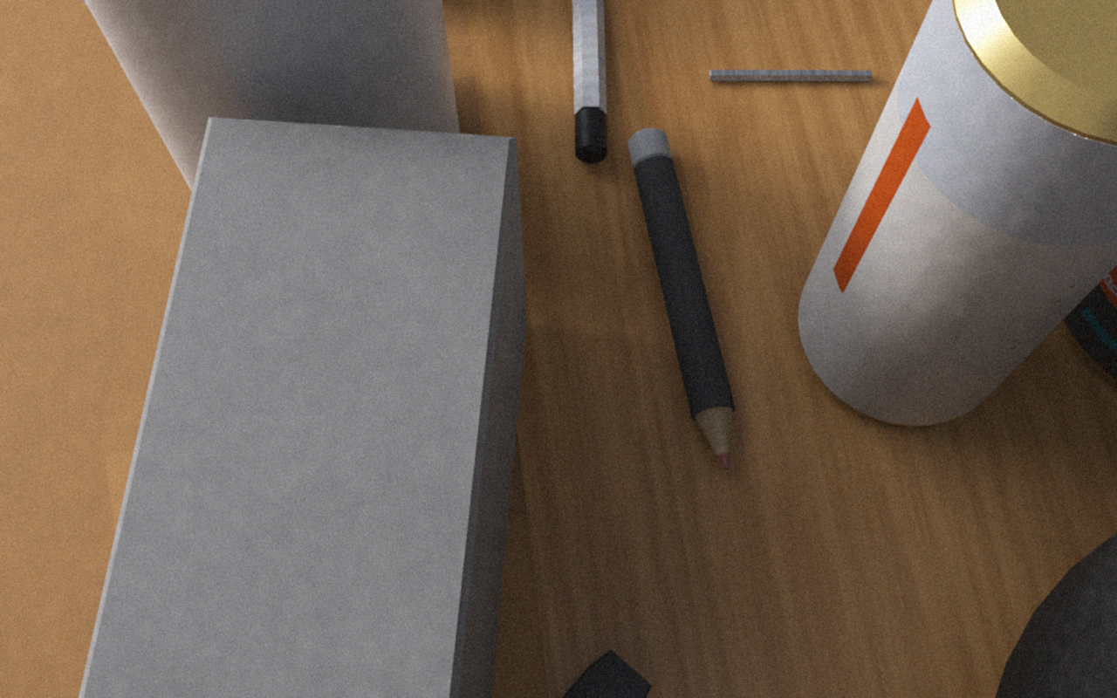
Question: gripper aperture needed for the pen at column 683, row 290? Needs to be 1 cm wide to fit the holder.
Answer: 1.1 cm.

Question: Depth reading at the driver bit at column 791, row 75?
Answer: 32.8 cm.

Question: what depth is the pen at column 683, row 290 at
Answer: 29.4 cm.

